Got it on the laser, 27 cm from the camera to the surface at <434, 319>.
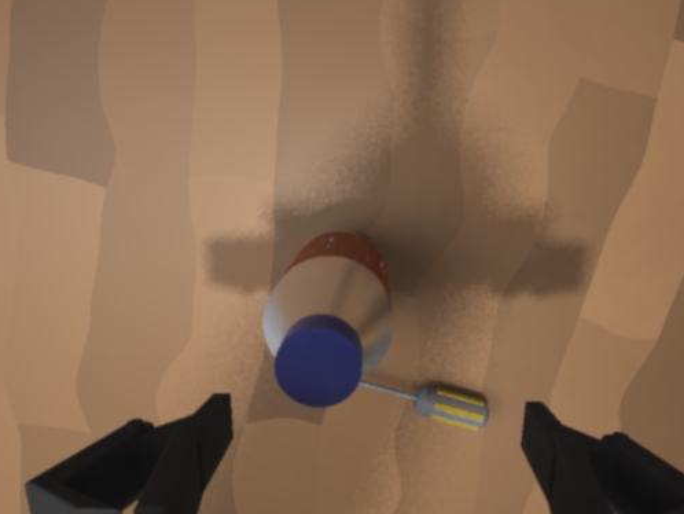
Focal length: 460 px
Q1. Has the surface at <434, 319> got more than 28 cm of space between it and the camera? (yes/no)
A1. no

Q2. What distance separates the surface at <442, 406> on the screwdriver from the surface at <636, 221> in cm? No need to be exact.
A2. roughly 15 cm

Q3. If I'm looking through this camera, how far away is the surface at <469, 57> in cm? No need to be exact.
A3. roughly 24 cm

